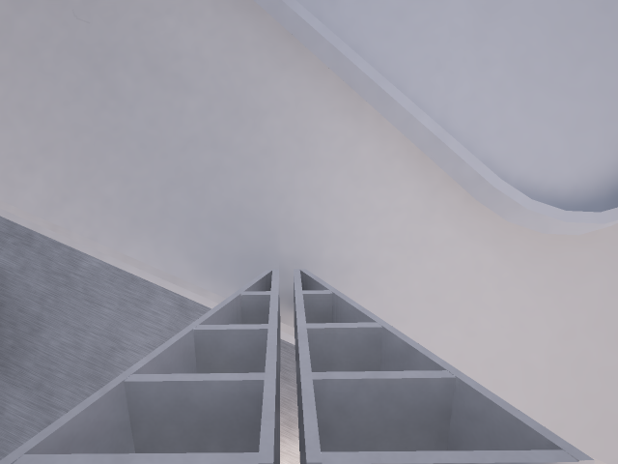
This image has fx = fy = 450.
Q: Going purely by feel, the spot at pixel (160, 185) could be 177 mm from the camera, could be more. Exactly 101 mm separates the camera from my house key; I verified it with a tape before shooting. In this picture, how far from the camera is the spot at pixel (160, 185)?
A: approximately 134 mm
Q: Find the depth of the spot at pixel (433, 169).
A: approximately 145 mm
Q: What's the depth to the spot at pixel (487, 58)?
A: approximately 156 mm
